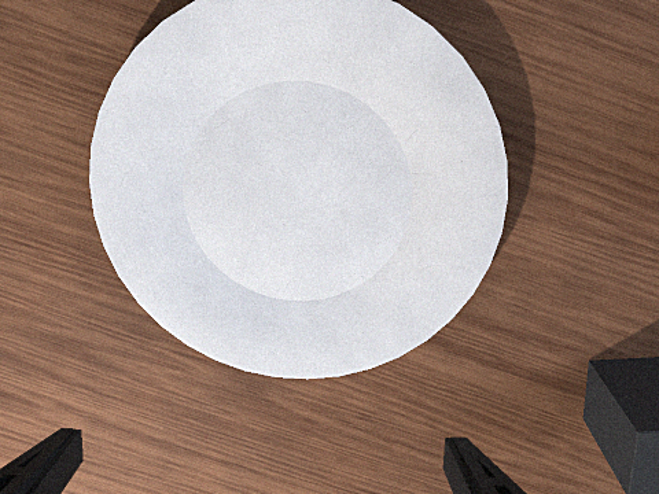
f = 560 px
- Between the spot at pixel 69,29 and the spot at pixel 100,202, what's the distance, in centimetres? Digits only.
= 9.4
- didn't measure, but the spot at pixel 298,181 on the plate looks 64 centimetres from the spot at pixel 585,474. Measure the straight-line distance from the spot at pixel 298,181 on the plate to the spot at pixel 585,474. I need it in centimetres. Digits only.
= 29.3
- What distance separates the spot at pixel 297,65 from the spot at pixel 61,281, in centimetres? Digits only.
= 20.7
